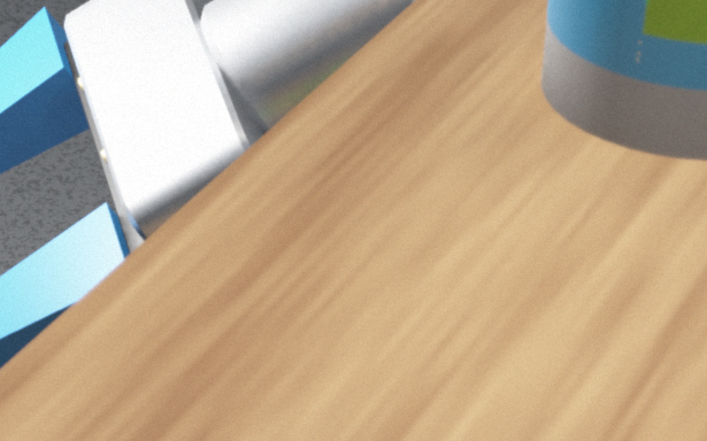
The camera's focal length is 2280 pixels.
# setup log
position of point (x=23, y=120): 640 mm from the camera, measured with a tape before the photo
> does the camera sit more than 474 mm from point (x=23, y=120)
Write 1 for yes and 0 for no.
1
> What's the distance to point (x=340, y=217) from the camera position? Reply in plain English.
Point (x=340, y=217) is at a depth of 375 mm.
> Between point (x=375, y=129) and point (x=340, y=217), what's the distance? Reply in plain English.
In the real scene, point (x=375, y=129) and point (x=340, y=217) are separated by 33 mm, point to point.
